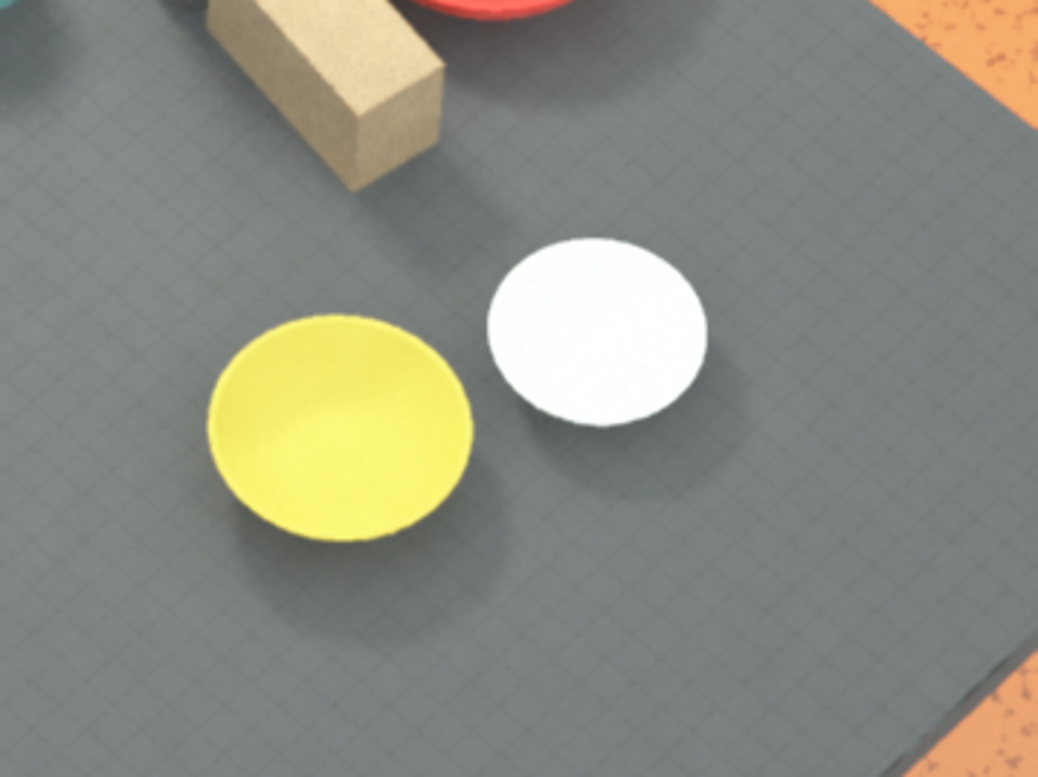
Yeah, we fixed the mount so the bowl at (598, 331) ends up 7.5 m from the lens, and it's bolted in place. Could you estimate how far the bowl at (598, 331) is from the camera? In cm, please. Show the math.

Distance = 750.0 cm (your figure)
No estimate is needed, so the answer is 750.0 cm.
